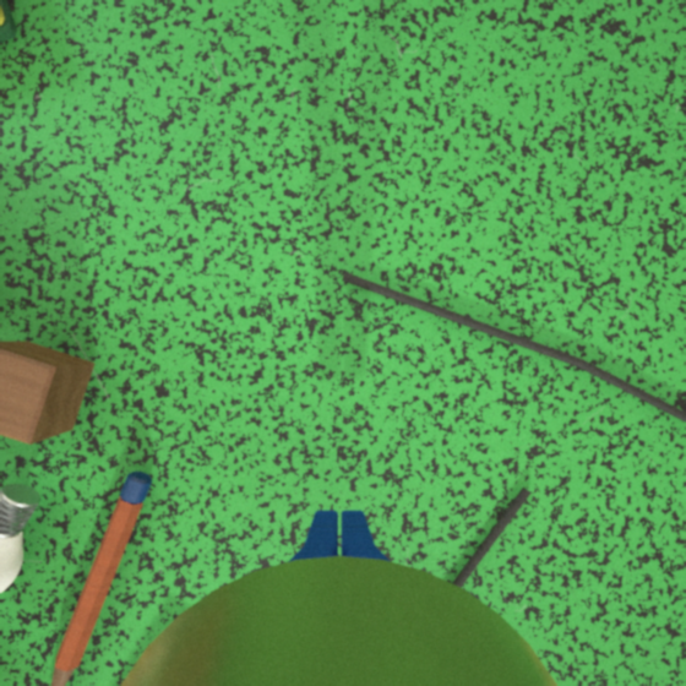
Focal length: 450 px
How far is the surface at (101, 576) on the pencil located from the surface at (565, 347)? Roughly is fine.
about 21 cm
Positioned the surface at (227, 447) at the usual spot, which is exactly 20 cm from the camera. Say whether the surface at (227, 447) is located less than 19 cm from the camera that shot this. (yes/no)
no
